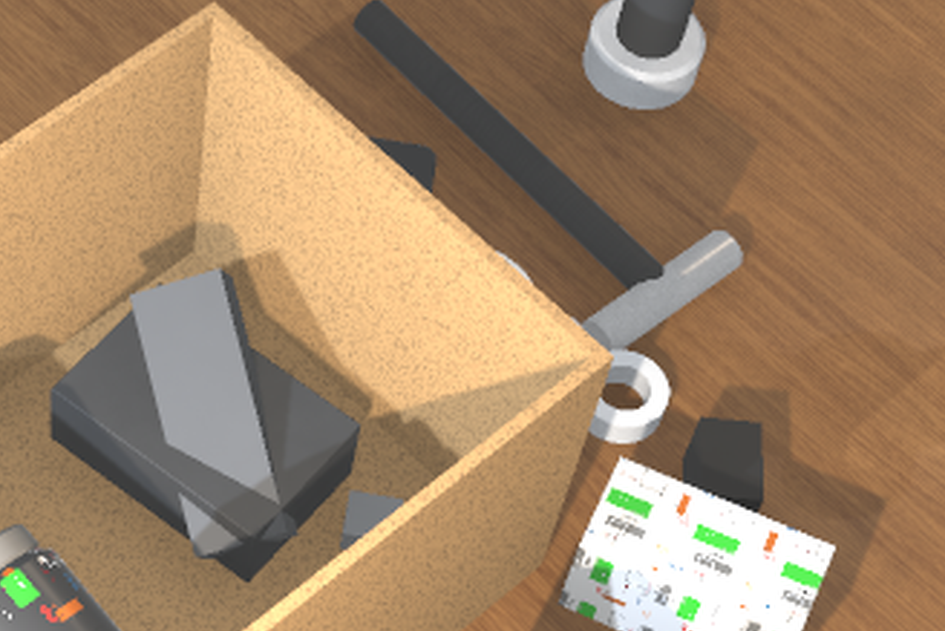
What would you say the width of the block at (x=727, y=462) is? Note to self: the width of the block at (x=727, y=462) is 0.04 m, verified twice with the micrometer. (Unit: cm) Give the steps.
Real size ≈ 4.0 cm (as stated)
No estimate is needed, so the answer is 4.0 cm.
